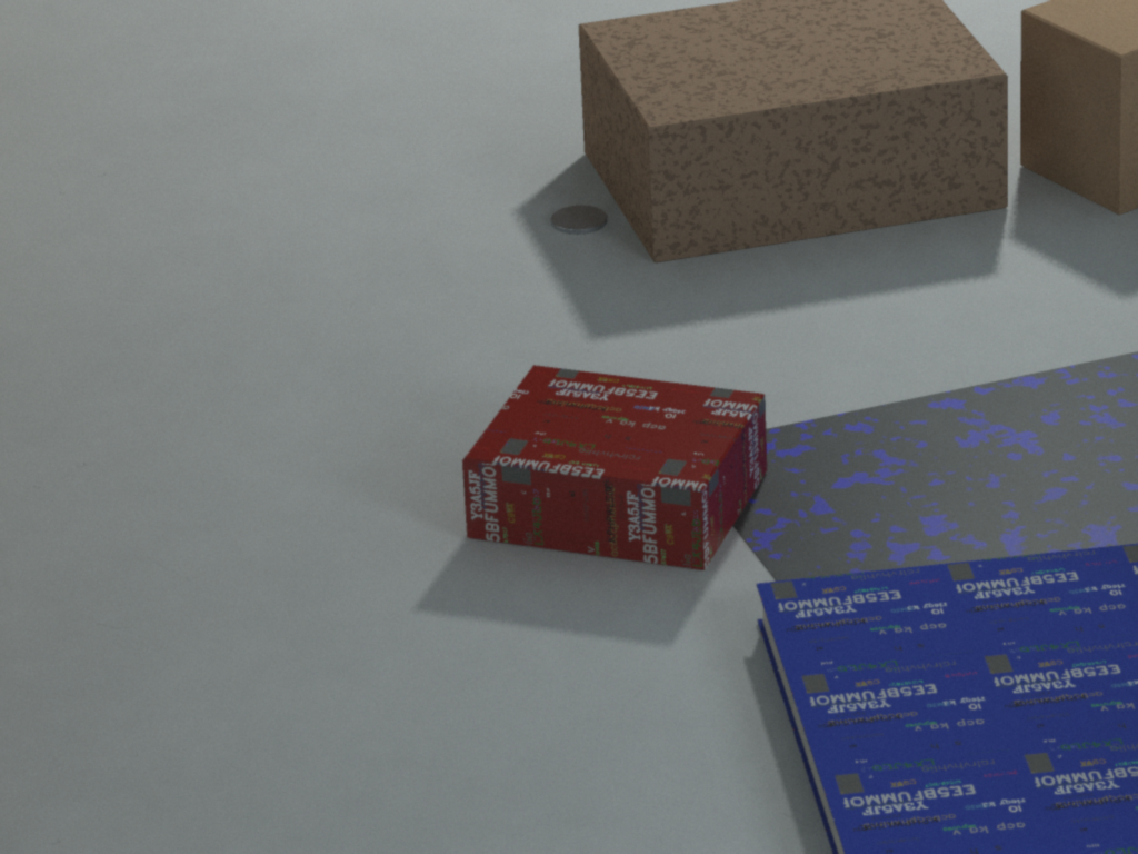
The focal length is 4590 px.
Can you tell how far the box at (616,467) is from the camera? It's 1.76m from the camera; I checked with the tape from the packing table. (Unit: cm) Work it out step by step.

Distance ~ 176.0 cm (as stated)
Answer: 176.0 cm
